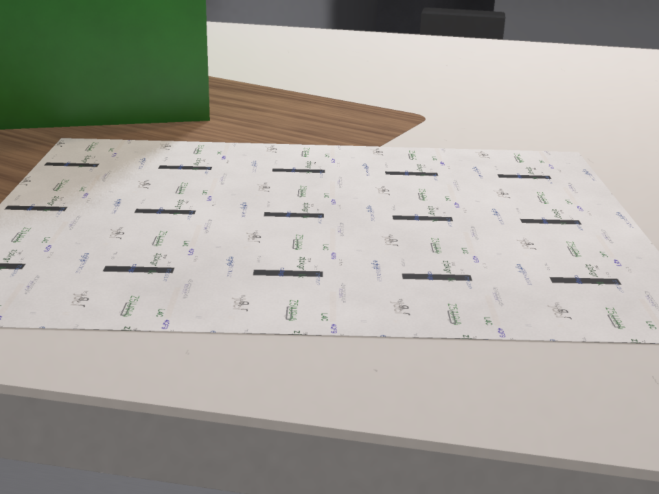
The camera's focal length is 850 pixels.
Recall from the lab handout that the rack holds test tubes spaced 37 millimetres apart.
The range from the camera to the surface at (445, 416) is 258 millimetres.
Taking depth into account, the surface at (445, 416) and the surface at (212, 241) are 148 millimetres apart.
